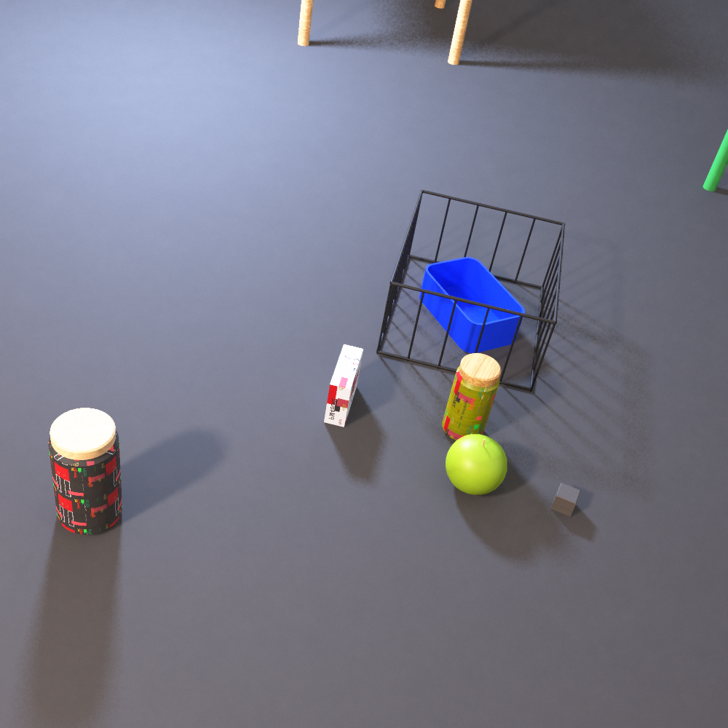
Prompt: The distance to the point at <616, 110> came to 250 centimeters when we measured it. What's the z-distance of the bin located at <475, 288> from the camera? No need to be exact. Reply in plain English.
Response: 176 centimeters.

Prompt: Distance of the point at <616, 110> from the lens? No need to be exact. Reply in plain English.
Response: The depth is 250 centimeters.

